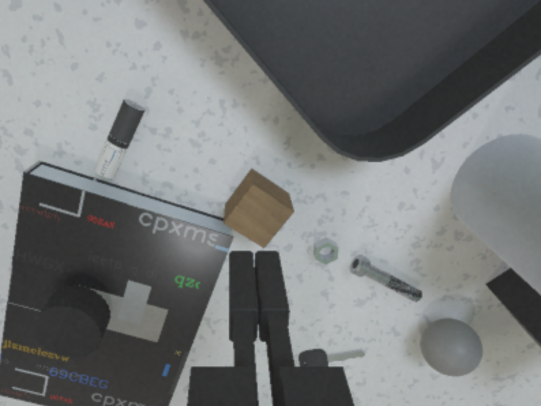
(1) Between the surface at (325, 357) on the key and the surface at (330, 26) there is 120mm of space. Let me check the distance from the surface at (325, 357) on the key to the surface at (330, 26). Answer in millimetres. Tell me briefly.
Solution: Straight line: 120mm.
